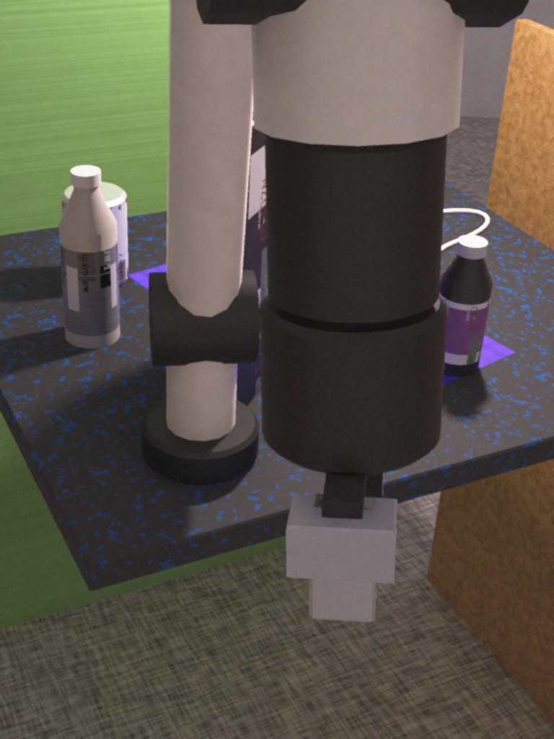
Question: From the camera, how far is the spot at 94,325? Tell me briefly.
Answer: The camera is 116.8 centimetres from the spot at 94,325.

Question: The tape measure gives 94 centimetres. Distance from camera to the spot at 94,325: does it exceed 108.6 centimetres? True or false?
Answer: False

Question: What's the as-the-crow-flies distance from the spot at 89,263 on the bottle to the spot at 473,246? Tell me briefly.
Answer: 31.3 centimetres

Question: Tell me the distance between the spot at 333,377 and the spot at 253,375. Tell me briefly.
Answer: It comes to 60.9 centimetres.

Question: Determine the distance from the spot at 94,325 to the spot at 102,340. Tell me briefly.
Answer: I get 1.7 centimetres.

